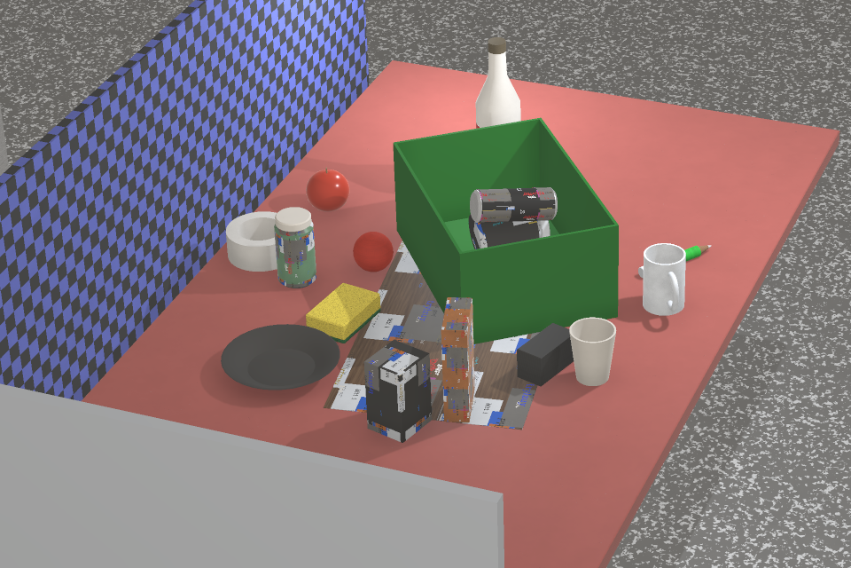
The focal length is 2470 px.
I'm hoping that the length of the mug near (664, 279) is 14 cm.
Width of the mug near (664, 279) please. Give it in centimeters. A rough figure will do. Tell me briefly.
I'd estimate 6 cm.

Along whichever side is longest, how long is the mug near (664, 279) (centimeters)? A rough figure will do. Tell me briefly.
It's about 12 cm long.

